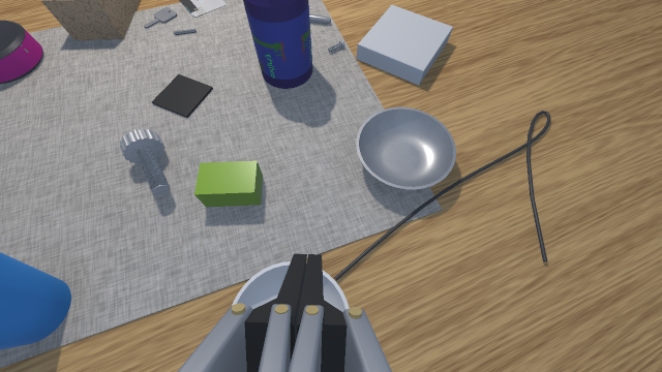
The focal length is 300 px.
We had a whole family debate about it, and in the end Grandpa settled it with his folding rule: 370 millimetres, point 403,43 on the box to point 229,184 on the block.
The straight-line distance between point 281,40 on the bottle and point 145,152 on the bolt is 239 millimetres.
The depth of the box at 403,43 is 501 millimetres.
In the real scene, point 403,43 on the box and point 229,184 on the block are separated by 370 millimetres, point to point.
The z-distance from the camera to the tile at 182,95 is 479 millimetres.
